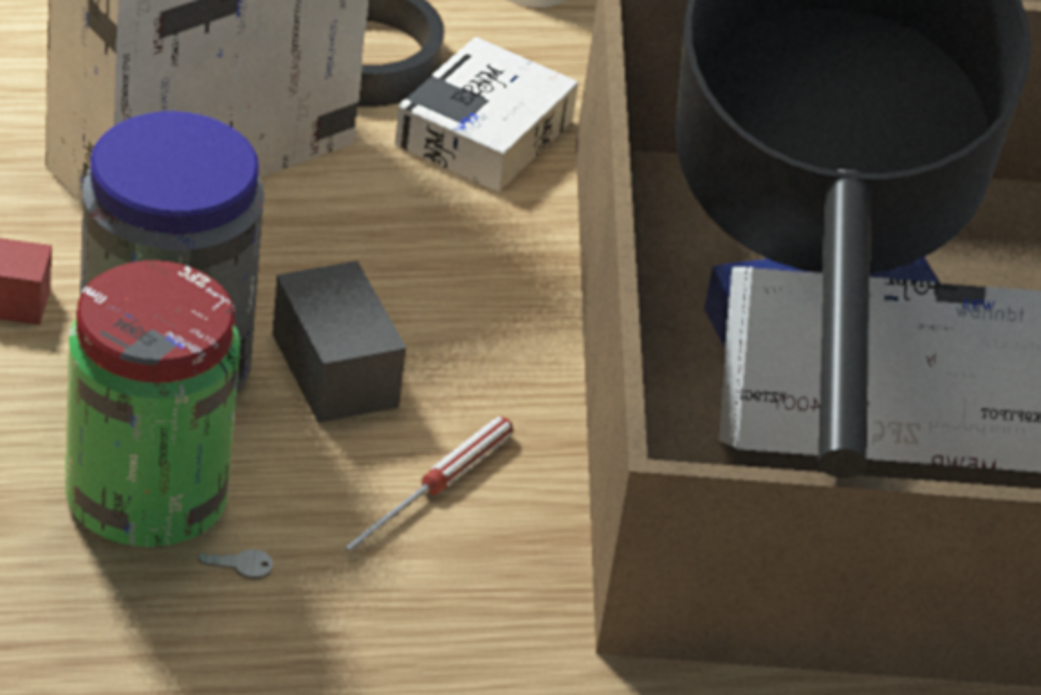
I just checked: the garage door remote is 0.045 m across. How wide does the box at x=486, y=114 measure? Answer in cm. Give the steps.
Depth ≈ 181.6 cm
Edges: (422, 84), (549, 142)
Apparent size = √((549 − 422)² + (142 − 84)²) = 140 px
Focal length ≈ 3230 px
Physical size = depth × apparent size ÷ focal length = 181.6 × 140 ÷ 3230 = 7.9 cm
